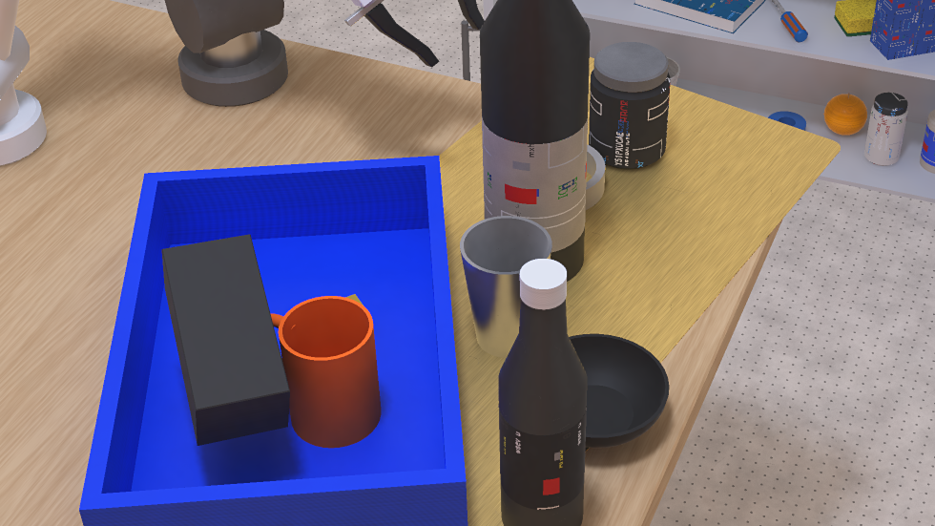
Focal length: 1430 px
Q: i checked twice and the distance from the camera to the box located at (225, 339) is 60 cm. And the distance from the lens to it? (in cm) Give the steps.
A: Depth = 60.0 cm (given)
There's nothing to calculate: the depth is 60.0 cm.
